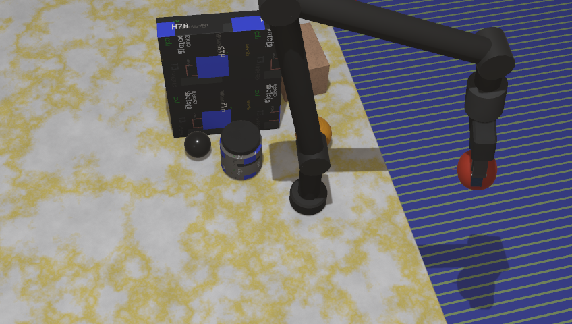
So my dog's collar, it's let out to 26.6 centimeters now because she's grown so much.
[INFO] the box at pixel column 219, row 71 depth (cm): 138.1
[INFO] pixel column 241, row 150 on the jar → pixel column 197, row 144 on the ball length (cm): 11.6
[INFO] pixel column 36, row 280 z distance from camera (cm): 133.5
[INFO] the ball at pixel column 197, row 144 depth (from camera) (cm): 146.5
